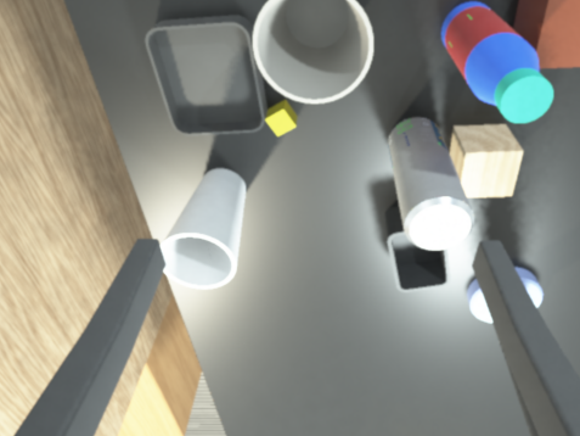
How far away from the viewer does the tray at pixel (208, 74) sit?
39.4 cm

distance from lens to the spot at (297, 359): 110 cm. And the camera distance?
110 cm

